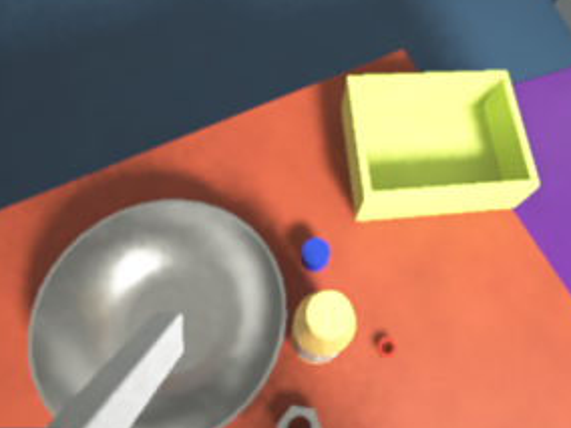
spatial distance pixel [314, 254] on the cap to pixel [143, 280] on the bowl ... 15 cm
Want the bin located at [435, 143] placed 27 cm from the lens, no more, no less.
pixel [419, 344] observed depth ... 49 cm
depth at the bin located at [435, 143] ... 56 cm
